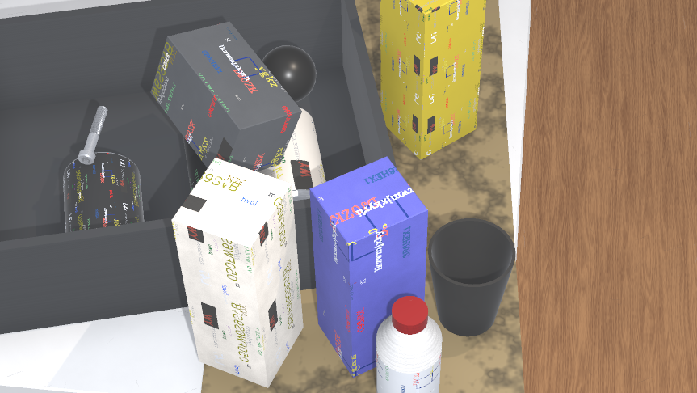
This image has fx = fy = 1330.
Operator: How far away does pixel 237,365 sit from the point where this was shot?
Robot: 118.6 cm
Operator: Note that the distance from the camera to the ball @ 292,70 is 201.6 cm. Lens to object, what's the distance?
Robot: 201.6 cm
